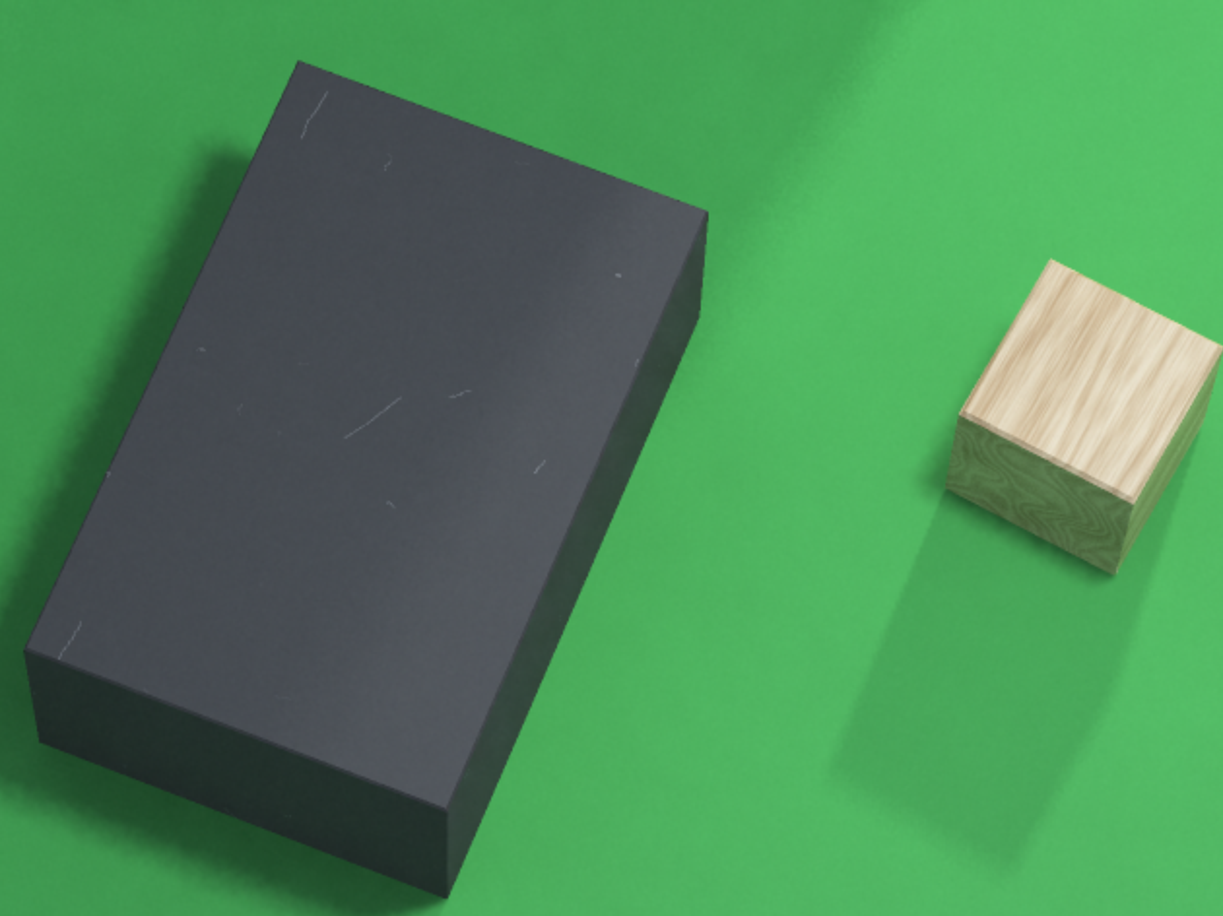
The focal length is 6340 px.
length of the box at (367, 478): 0.22 m
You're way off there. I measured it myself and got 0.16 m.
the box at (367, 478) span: 0.16 m
